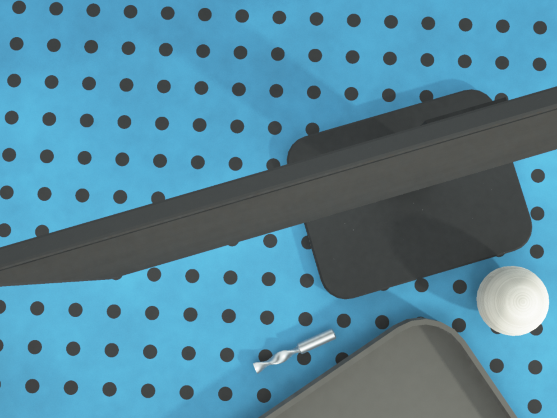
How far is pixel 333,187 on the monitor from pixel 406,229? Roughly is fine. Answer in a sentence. It comes to 0.4 metres.
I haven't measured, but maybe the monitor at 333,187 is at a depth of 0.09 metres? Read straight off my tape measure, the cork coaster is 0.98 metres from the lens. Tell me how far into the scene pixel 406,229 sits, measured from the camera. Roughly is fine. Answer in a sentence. I'd say 0.77 metres.
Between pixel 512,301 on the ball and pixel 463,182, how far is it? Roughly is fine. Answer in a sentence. The distance is about 0.13 metres.
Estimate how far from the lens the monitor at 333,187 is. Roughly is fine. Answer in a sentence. That's 0.38 metres.
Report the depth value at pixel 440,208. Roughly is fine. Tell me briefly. 0.77 metres.
